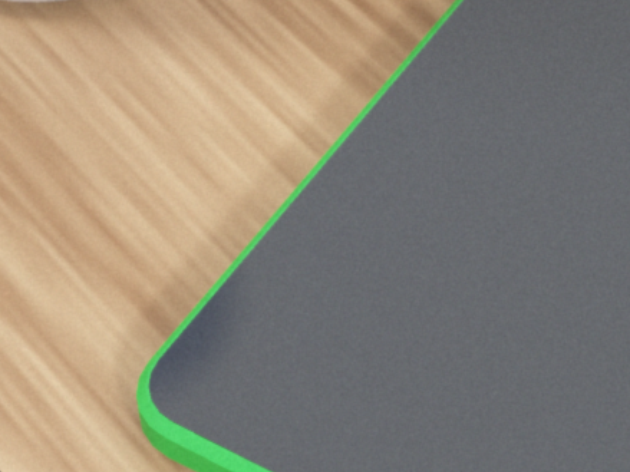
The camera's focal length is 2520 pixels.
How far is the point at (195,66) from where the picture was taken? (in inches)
17.1 inches
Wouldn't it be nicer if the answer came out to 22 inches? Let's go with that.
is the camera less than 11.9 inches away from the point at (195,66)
nope
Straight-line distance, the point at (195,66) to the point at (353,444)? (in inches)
3.6 inches
